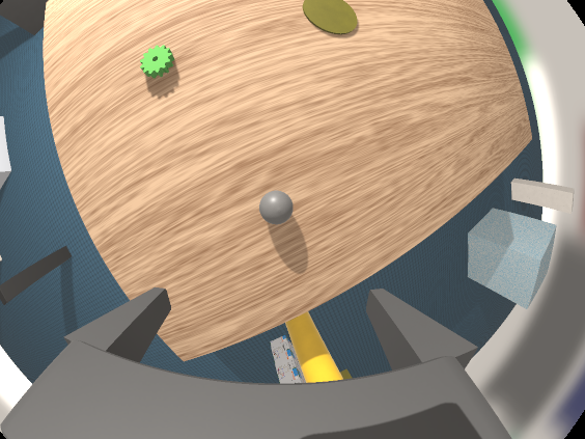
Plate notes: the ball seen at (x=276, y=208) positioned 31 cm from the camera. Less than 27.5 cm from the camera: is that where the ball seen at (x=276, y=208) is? Nope.
